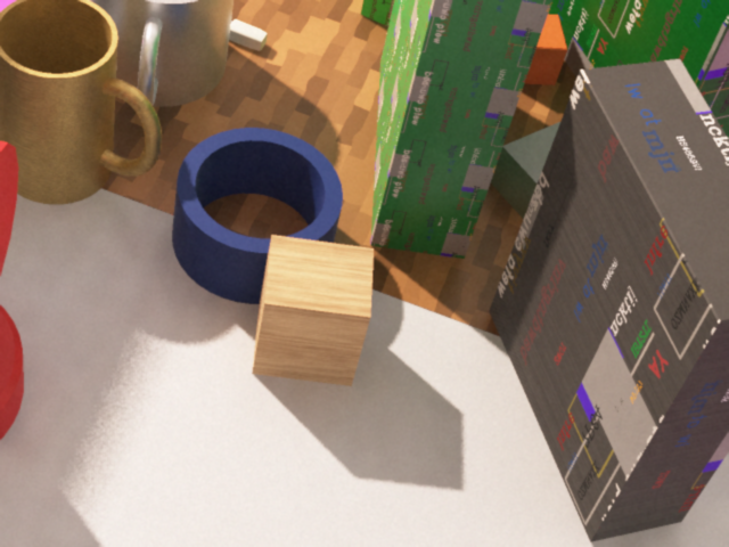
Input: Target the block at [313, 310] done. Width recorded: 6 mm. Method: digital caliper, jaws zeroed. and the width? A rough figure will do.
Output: About 6 centimetres, going by the photo. Is 6 mm a typo?
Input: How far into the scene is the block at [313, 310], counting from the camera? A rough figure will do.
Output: 78 centimetres.
